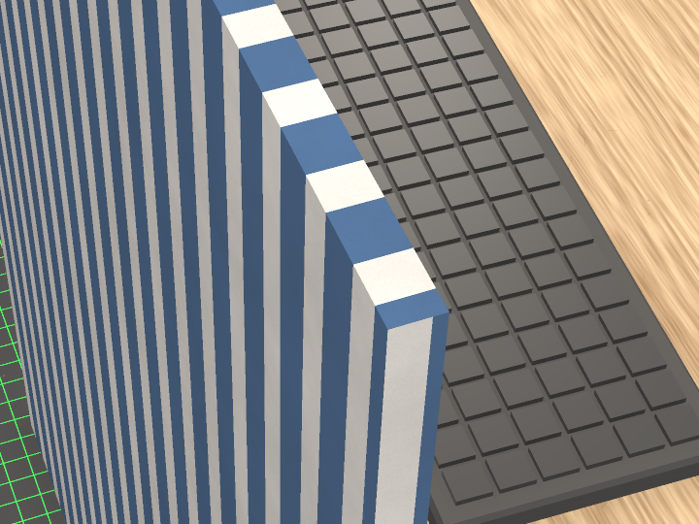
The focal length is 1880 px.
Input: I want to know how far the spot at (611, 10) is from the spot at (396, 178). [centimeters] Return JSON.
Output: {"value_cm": 18.3}
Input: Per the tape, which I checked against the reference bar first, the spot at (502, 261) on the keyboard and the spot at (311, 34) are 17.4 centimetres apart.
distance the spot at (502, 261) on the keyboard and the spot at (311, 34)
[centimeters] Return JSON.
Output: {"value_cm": 17.4}
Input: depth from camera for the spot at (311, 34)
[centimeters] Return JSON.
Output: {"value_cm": 93.7}
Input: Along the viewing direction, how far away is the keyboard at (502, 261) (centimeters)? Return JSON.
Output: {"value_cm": 83.7}
